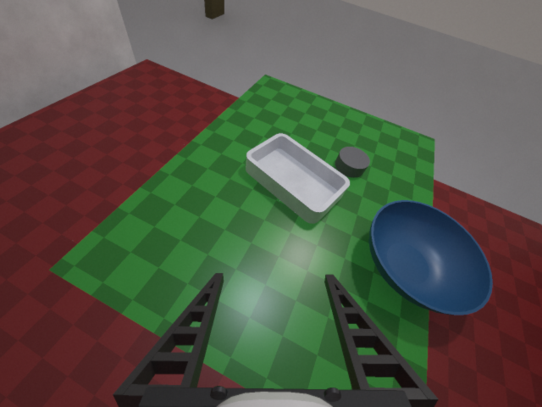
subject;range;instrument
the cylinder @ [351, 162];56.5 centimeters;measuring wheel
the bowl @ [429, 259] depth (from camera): 46.9 centimeters
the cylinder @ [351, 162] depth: 56.5 centimeters
